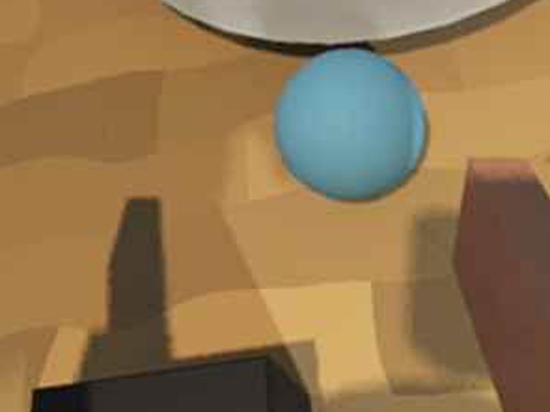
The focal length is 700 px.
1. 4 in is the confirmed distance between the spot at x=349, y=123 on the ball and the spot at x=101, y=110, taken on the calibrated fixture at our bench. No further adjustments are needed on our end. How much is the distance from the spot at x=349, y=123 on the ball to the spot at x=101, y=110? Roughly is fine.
4 in
